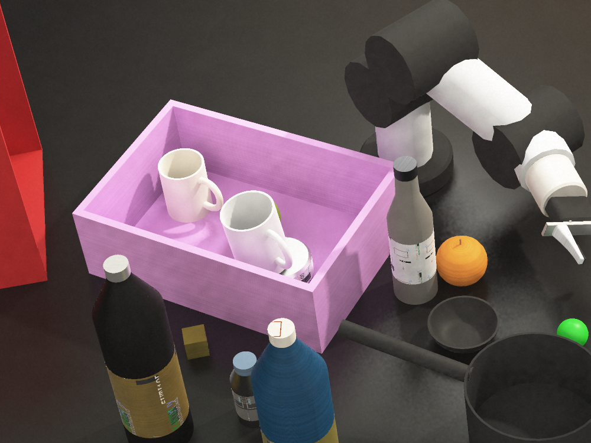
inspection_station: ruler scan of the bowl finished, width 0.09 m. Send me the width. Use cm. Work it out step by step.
True size: about 9.0 cm (as stated)
So the width is 9.0 cm.
